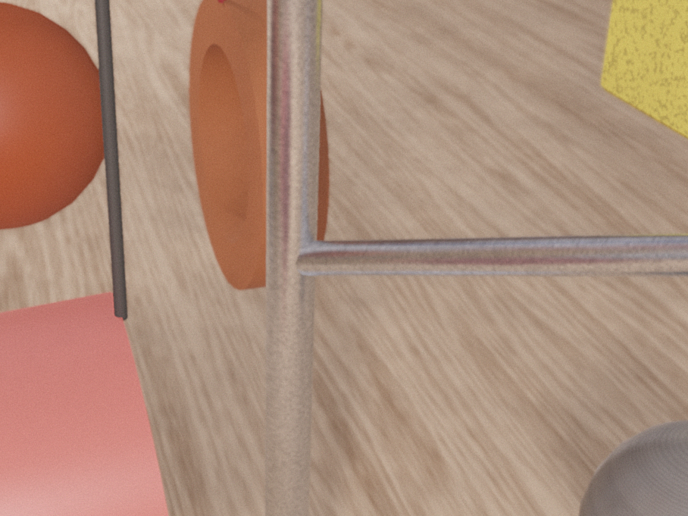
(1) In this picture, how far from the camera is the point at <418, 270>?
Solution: Looks like 12.5 in.
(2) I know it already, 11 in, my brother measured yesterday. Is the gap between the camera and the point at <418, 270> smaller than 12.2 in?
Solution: Yes
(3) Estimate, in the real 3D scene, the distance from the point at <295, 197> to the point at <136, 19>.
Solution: I get 41.4 in.
